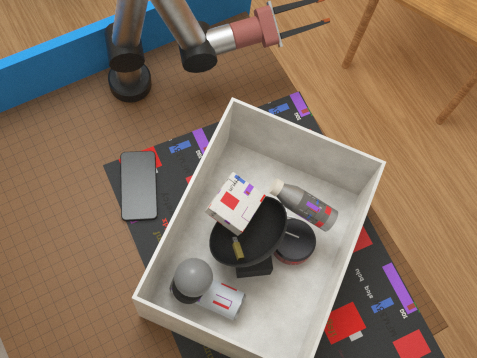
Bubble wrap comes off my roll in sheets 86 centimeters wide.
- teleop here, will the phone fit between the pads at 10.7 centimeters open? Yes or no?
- Yes.
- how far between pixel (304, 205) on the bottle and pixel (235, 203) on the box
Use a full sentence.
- The vector from pixel (304, 205) on the bottle to pixel (235, 203) on the box has a length of 12.2 centimeters.
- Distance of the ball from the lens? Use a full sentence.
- Measured from the camera, the ball is 105.1 centimeters away.
